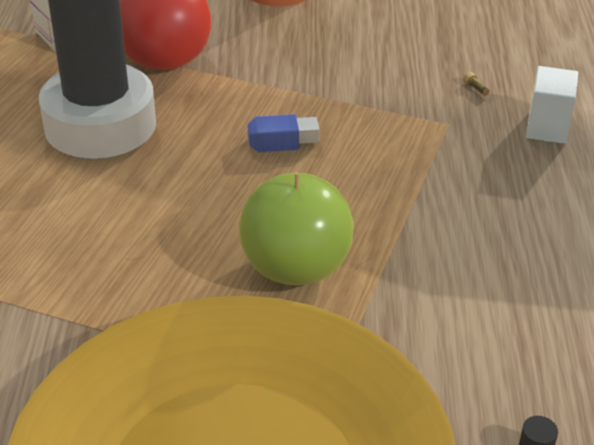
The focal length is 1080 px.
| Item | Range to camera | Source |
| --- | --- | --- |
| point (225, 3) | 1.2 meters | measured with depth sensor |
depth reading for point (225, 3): 1.2 meters.
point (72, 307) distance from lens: 0.834 meters.
